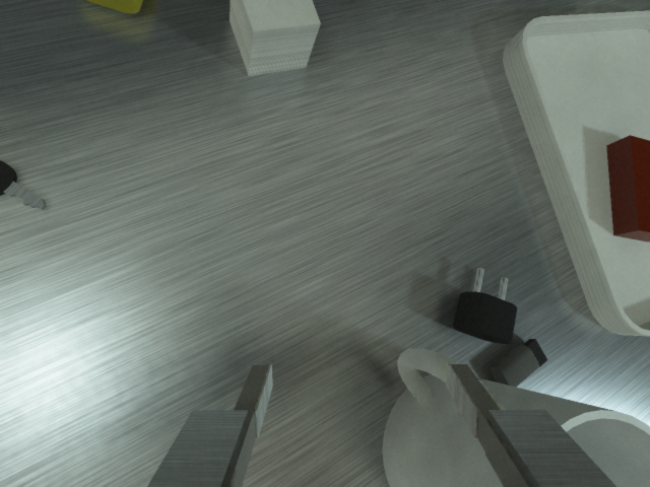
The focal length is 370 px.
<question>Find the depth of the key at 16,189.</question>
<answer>19.5 centimetres</answer>
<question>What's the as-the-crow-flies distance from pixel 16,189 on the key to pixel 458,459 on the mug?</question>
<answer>25.2 centimetres</answer>
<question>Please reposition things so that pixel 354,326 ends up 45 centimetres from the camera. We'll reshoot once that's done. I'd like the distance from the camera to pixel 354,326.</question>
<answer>23.2 centimetres</answer>
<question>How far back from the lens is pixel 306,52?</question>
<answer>24.1 centimetres</answer>
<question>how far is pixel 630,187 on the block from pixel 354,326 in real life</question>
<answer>24.6 centimetres</answer>
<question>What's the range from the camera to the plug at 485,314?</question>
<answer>22.9 centimetres</answer>
